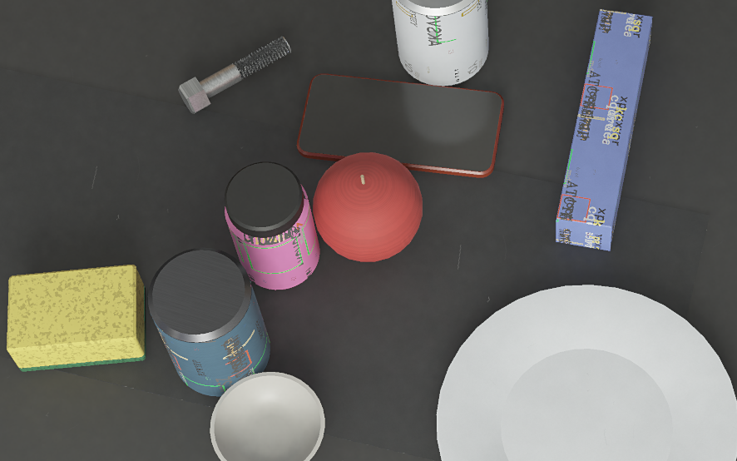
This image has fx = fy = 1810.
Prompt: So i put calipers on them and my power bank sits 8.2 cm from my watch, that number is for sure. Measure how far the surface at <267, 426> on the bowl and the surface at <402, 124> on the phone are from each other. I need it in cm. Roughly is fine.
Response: I'd say 27 cm.

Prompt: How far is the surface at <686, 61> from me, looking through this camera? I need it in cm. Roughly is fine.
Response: It's 146 cm away.

